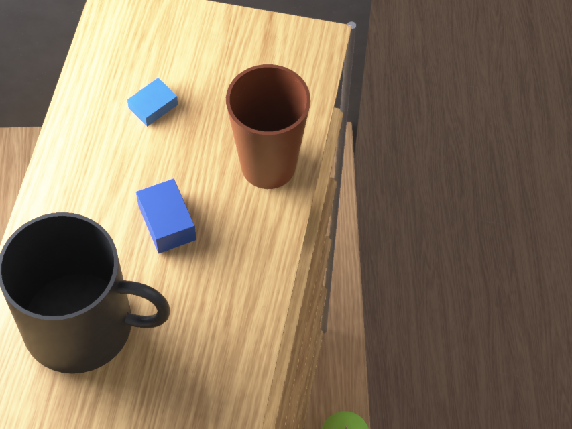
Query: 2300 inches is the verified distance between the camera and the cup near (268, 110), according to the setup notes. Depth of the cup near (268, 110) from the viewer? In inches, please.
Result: 2300 inches can't be right. It looks like about 42.2 inches.
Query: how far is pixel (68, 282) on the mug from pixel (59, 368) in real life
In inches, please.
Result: About 3 inches
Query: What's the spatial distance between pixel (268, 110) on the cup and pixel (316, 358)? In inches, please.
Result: About 30 inches
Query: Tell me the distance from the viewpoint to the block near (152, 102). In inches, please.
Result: About 43.9 inches
